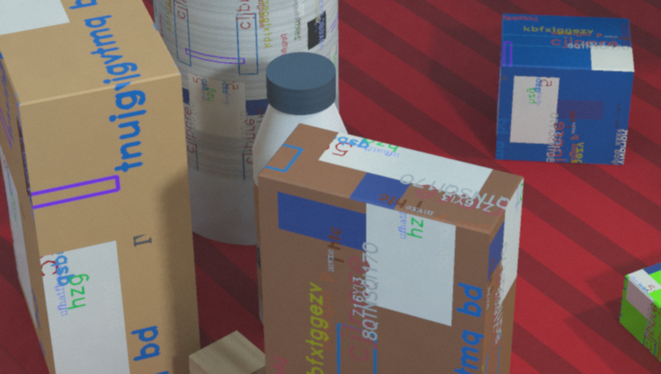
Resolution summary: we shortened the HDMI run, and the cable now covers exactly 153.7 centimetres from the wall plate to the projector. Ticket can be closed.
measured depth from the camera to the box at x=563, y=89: 88.7 centimetres
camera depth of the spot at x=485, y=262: 61.4 centimetres
